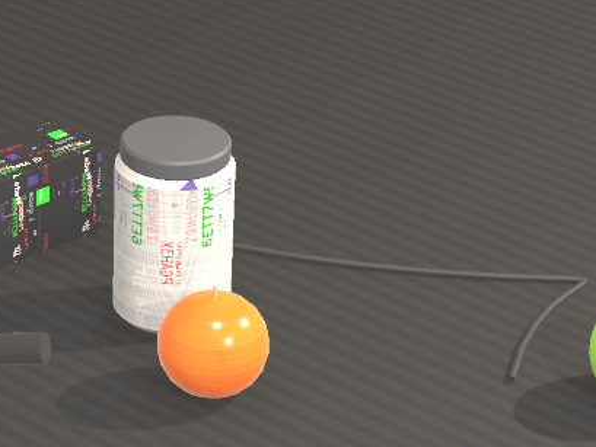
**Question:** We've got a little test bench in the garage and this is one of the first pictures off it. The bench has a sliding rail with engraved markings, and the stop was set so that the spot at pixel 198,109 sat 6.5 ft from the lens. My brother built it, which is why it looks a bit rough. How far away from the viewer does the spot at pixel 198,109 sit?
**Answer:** 6.5 ft

